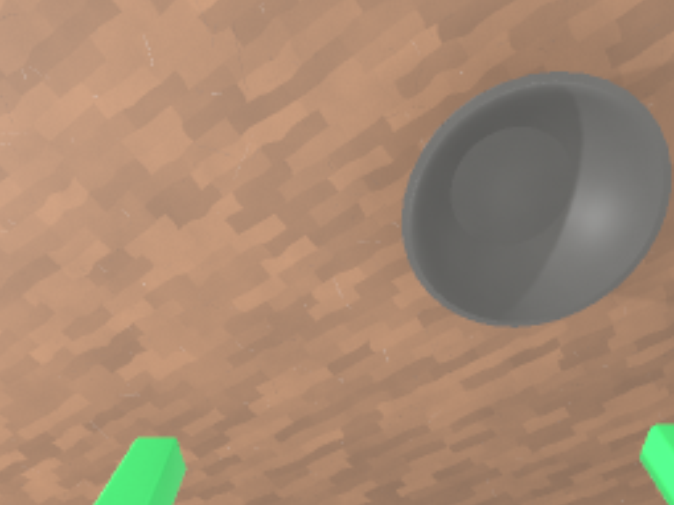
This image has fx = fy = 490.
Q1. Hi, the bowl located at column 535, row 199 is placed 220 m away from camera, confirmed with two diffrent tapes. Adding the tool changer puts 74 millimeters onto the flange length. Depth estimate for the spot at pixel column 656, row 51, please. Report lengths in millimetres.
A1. Approximately 196 millimeters.

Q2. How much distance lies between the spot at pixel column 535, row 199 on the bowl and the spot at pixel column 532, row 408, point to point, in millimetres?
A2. Straight line: 132 millimeters.

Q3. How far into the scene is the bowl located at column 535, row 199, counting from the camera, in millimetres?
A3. That 220 m doesn't fit this picture. I'd estimate 219 millimeters.

